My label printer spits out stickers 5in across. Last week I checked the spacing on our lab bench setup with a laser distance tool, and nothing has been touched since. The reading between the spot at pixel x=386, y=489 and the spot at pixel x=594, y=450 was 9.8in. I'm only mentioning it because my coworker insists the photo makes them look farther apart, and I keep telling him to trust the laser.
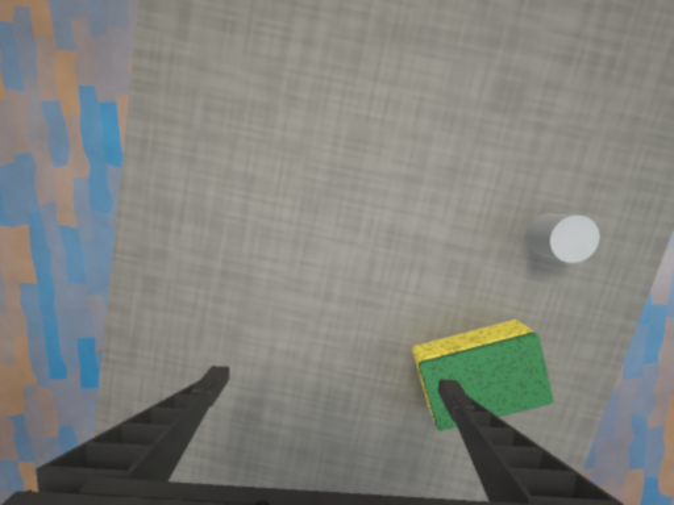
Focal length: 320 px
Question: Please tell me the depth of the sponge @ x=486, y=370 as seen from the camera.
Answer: 12.7in.

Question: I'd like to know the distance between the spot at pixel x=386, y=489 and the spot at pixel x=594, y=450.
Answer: 9.8in.

